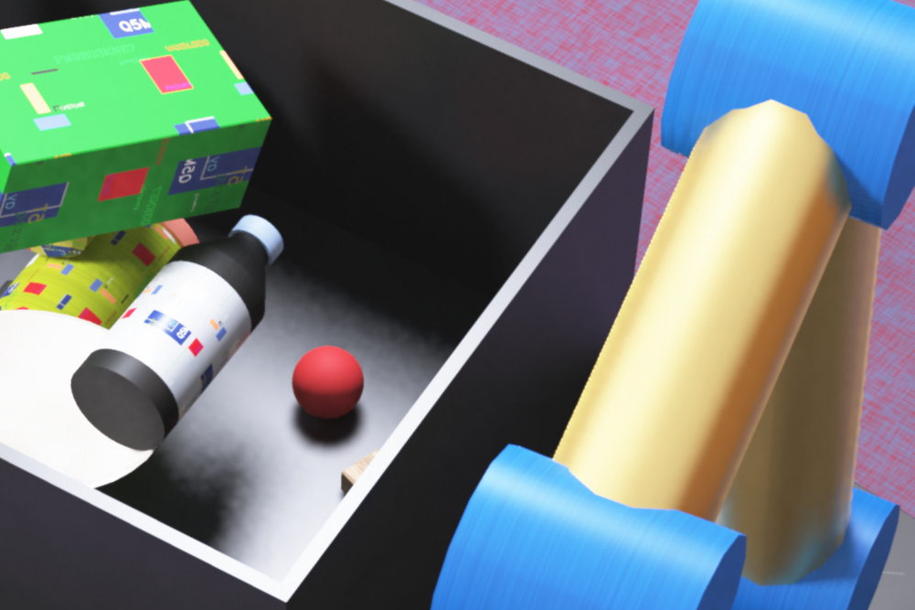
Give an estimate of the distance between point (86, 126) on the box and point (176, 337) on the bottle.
~13 cm
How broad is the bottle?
~6 cm
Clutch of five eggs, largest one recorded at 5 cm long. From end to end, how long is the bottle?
~16 cm
